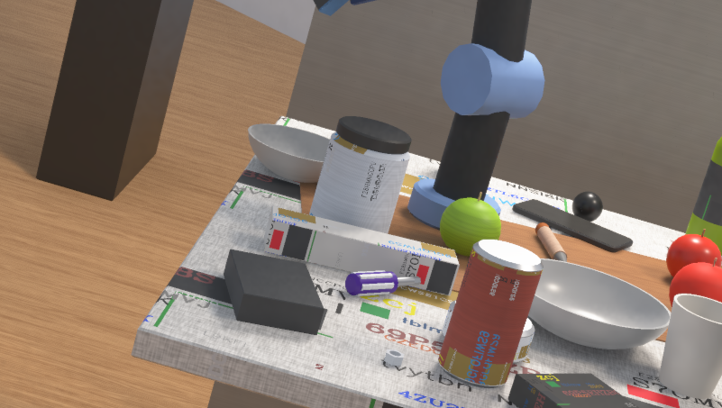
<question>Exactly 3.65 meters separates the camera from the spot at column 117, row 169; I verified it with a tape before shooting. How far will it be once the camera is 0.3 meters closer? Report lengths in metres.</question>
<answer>3.35 meters.</answer>
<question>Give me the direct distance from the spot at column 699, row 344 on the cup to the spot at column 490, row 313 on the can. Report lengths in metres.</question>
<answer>0.25 meters.</answer>
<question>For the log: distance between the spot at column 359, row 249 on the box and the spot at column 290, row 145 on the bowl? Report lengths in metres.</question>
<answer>0.37 meters.</answer>
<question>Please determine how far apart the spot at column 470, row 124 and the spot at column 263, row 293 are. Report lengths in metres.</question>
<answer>0.5 meters.</answer>
